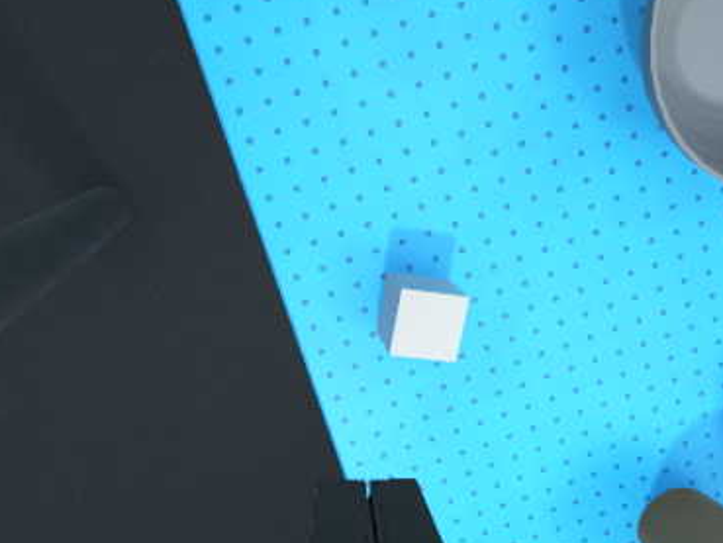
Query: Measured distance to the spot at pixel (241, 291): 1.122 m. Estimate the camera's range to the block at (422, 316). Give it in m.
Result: 0.332 m
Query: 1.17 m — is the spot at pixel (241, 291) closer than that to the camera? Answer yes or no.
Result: Yes
